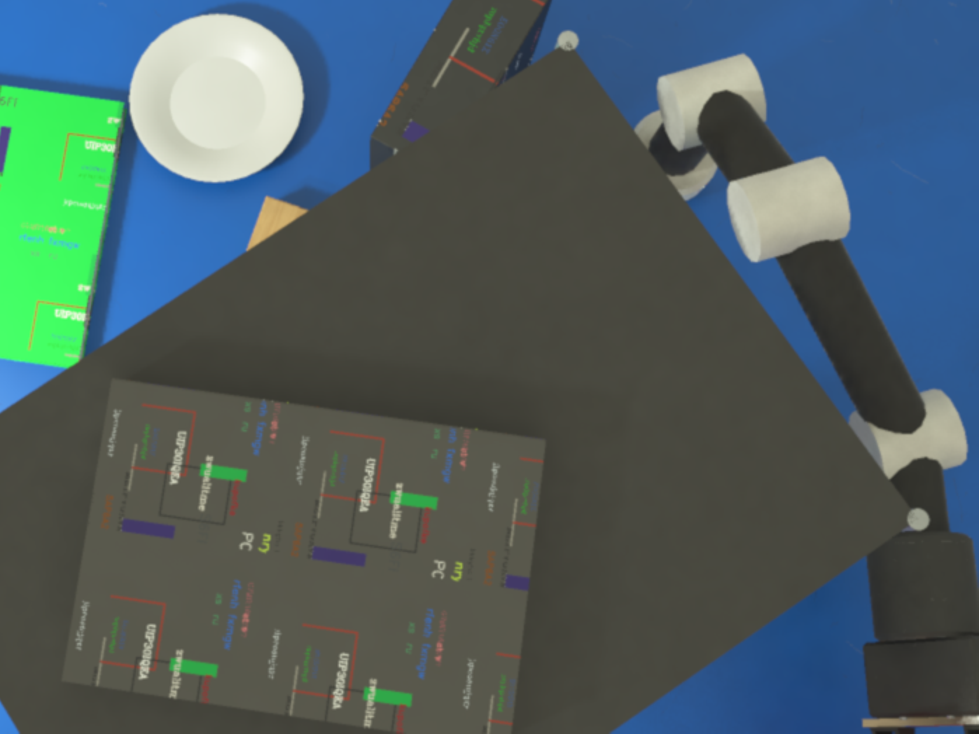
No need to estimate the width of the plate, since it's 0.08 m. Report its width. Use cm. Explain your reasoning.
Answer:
Real size ≈ 8.0 cm (as stated)
Answer: 8.0 cm
